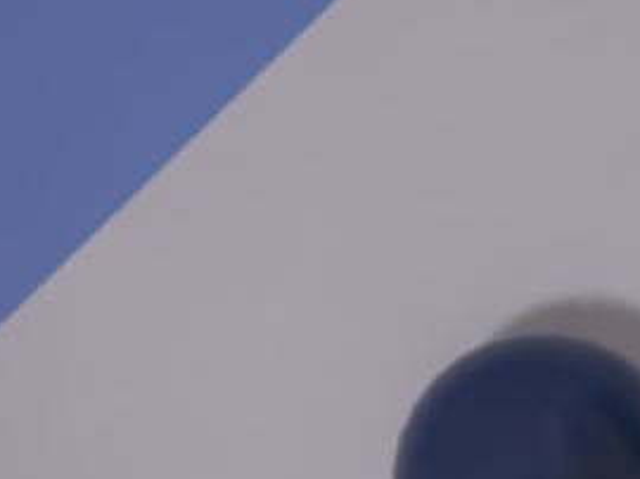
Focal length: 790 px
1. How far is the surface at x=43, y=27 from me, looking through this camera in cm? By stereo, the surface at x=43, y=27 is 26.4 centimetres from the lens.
The depth is 26.4 centimetres.
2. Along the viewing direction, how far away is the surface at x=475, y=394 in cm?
It's 15 centimetres away.
